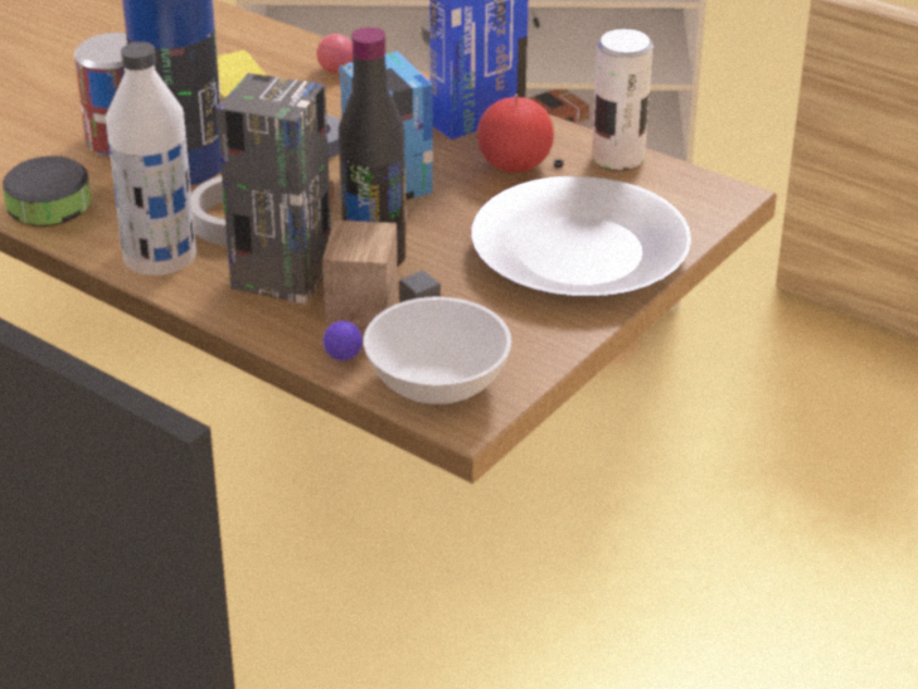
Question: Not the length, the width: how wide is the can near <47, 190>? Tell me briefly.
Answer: Looks like 8 centimetres.

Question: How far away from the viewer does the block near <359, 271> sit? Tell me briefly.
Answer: Around 161 centimetres.

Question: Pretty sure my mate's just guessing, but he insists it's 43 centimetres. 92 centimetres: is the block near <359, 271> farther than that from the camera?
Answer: yes

